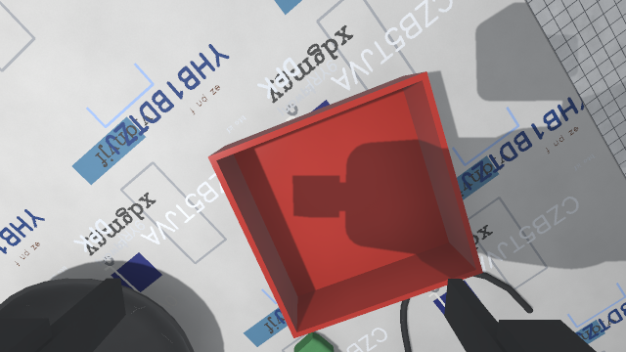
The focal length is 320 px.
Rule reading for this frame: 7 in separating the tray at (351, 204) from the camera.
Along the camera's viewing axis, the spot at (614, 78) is 26 in out.
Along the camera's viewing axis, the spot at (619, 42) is 25.3 in out.
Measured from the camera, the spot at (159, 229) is 7.1 in away.
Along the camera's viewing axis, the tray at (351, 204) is 7 in out.
